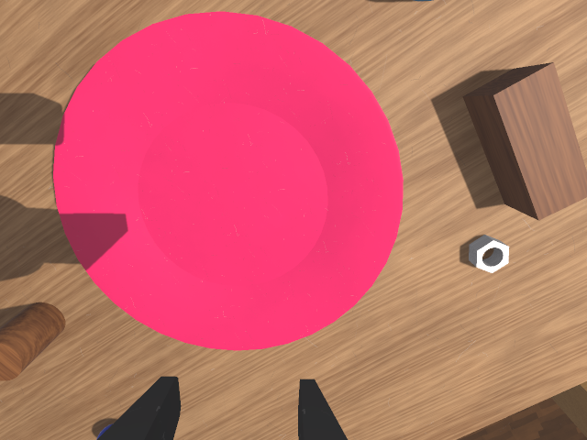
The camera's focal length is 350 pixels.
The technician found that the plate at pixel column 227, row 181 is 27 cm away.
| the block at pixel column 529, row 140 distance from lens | 22.5 cm |
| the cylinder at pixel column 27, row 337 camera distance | 27.3 cm |
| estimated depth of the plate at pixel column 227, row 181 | 27 cm |
